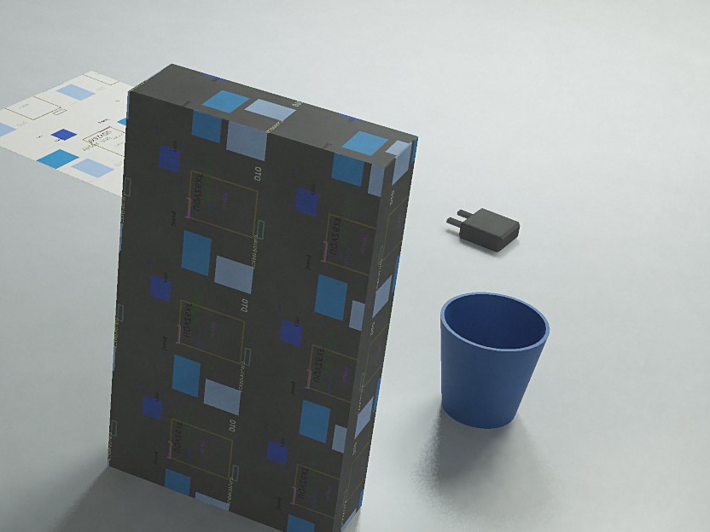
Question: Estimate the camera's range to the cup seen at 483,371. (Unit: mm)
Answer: 1271 millimetres

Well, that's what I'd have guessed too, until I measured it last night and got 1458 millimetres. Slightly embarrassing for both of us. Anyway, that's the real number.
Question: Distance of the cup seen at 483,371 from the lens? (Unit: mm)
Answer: 1458 millimetres

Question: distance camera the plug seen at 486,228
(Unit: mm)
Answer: 1799 millimetres

